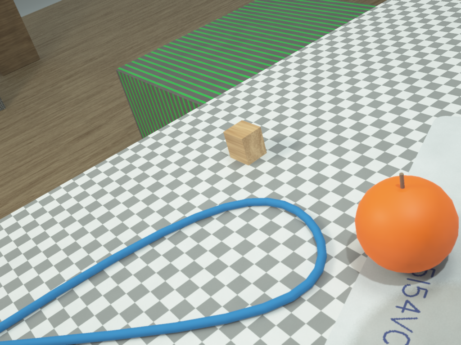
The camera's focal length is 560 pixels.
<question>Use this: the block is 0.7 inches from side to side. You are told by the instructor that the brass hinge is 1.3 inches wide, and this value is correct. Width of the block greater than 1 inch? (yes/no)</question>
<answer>No</answer>
